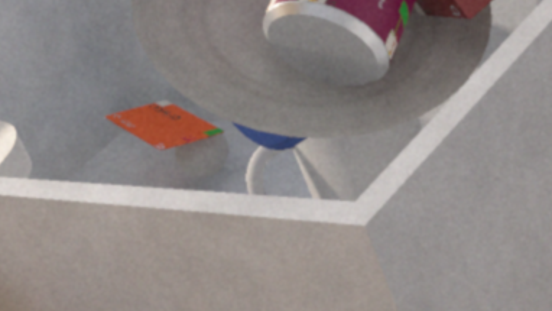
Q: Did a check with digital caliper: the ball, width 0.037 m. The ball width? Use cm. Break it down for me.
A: Physical size ≈ 3.7 cm (from the question)
So the width is 3.7 cm.
